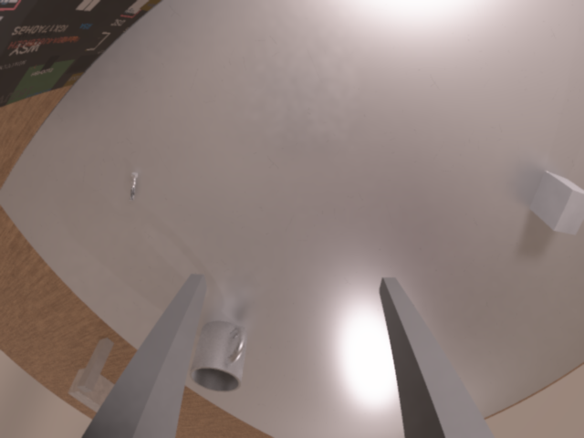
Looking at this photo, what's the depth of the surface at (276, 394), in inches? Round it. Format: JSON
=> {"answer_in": 20}
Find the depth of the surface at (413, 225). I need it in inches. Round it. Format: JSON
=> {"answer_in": 12}
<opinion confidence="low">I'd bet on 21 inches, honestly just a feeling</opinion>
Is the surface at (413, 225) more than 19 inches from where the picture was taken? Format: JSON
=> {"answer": false}
